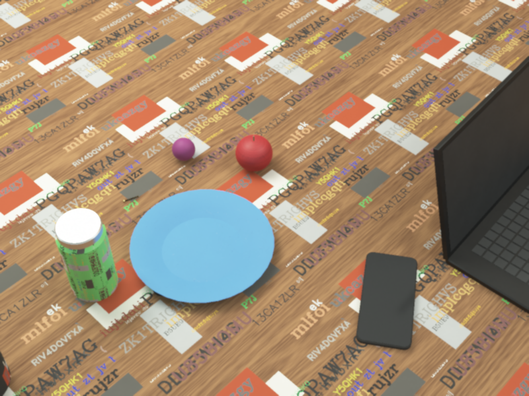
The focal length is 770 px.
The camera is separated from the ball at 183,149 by 130 centimeters.
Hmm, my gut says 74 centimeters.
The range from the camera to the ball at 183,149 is 130 centimeters.
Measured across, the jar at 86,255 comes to 7 centimeters.
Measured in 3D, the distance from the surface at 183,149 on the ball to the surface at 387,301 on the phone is 43 centimeters.
